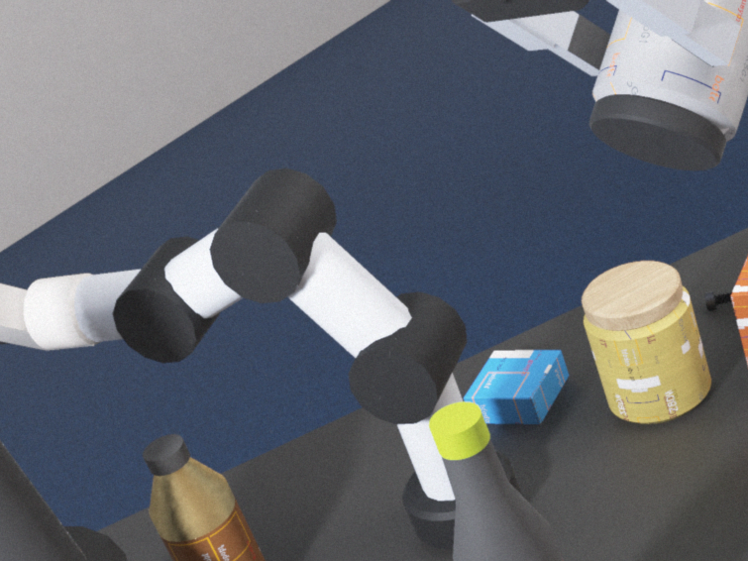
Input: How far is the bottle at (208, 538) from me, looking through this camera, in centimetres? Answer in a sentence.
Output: The range from the camera to the bottle at (208, 538) is 110.1 cm.
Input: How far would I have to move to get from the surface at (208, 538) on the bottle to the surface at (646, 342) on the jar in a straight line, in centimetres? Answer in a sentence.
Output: The distance from the surface at (208, 538) on the bottle to the surface at (646, 342) on the jar is 34.5 cm.
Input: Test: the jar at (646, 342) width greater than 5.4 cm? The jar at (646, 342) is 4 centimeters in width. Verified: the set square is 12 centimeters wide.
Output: no
